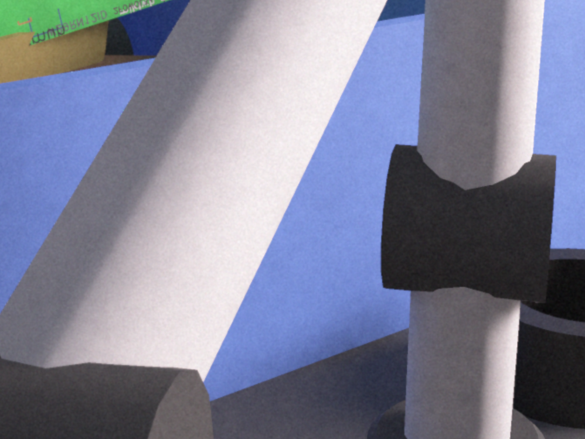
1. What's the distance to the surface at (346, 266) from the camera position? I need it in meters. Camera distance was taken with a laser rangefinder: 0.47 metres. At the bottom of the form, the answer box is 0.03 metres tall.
0.47 metres.
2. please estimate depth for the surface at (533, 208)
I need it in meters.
0.33 metres.
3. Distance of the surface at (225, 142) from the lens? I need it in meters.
0.19 metres.
